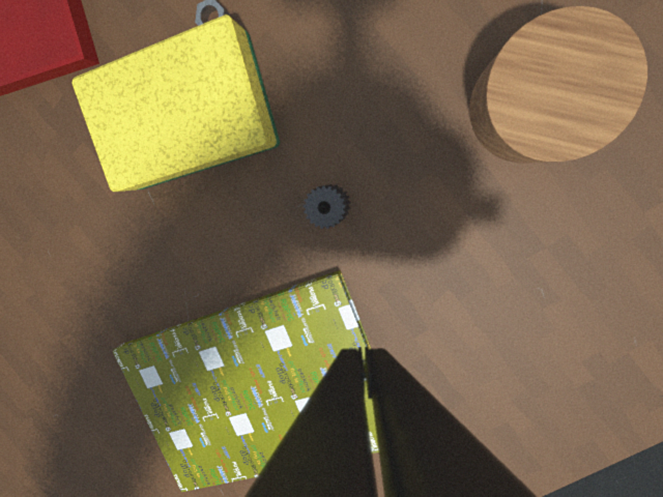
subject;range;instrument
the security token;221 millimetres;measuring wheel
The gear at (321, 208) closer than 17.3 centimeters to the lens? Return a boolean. false
